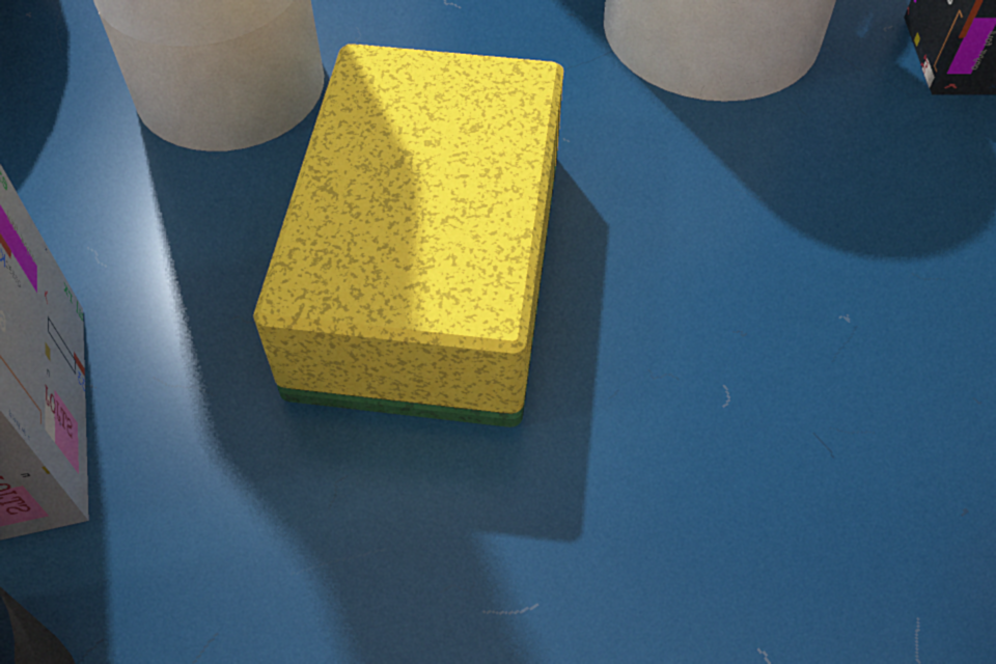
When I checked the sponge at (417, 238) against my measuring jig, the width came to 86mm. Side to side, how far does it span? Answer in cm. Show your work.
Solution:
Physical span ≈ 8.6 cm, as given
So the width is 8.6 cm.
